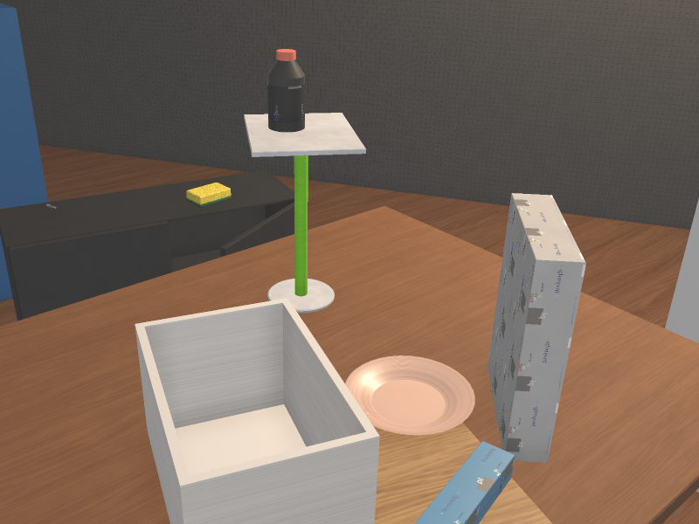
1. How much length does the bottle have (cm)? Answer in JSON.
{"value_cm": 12.9}
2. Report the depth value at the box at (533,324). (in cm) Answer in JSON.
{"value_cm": 86.6}
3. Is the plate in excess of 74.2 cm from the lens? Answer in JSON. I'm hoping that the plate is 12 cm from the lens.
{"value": true}
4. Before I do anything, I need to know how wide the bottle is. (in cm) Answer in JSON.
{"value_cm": 5.8}
